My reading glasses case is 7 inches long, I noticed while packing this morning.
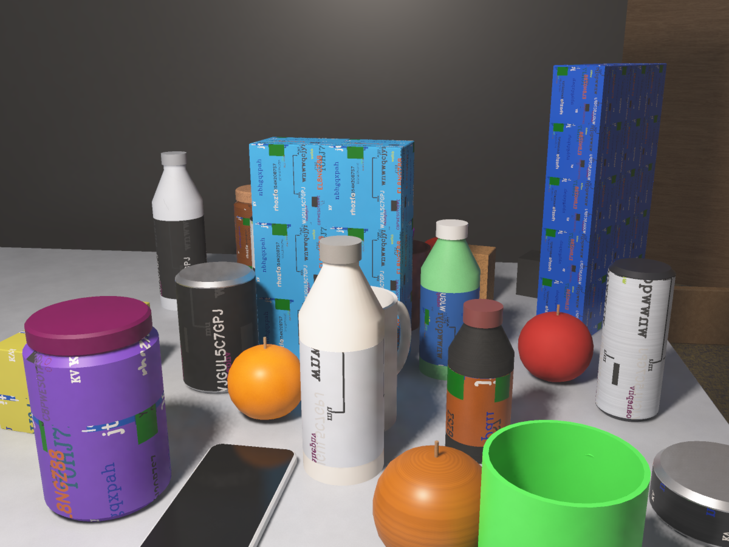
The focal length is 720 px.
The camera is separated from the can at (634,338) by 23.5 inches.
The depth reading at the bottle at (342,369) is 19.9 inches.
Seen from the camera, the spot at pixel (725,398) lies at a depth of 84.5 inches.
